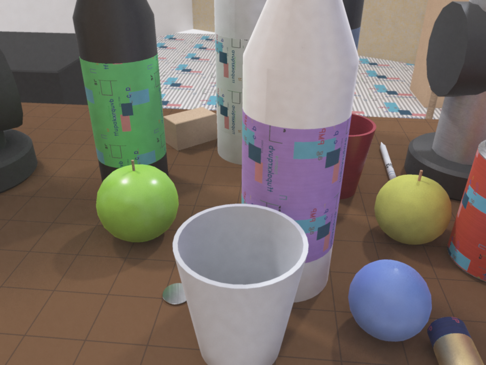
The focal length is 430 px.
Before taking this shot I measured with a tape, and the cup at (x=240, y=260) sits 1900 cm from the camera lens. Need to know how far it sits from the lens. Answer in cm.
1900 cm can't be right. It looks like about 31 cm.
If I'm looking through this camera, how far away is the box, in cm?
58 cm
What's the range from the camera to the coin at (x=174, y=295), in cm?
35 cm
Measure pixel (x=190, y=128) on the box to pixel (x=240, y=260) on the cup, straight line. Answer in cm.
30 cm
